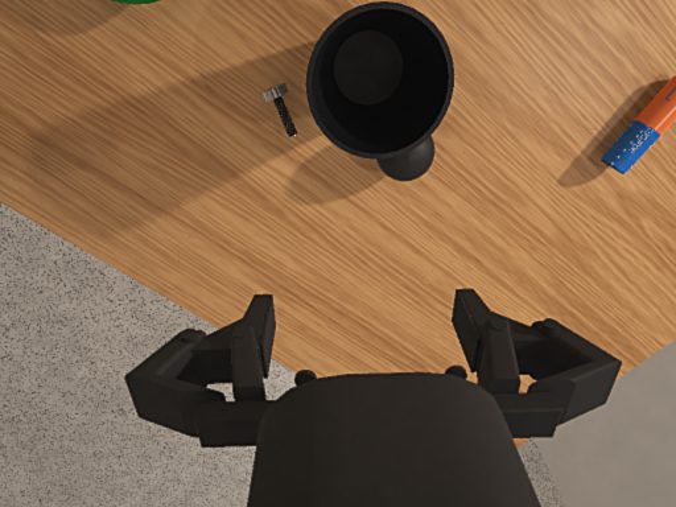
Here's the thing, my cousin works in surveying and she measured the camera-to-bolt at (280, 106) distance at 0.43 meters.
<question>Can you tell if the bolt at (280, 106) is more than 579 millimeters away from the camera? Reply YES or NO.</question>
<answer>NO</answer>
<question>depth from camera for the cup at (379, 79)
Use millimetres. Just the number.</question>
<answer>429</answer>
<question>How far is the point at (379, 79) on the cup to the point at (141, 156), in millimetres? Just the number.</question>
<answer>260</answer>
